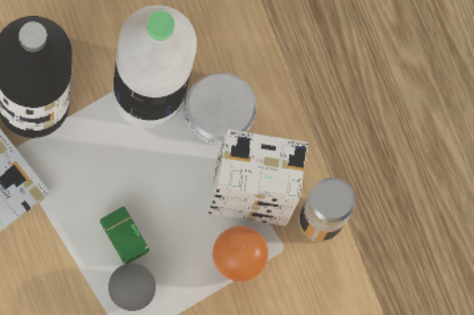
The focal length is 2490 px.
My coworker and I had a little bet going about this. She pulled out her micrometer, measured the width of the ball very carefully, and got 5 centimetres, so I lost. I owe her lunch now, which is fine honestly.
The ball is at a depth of 269 centimetres.
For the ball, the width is 5 centimetres.
